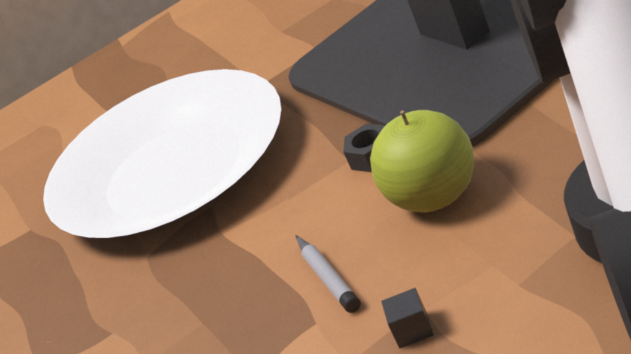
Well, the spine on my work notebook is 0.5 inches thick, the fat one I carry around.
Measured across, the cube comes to 0.9 inches.
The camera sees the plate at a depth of 40.1 inches.
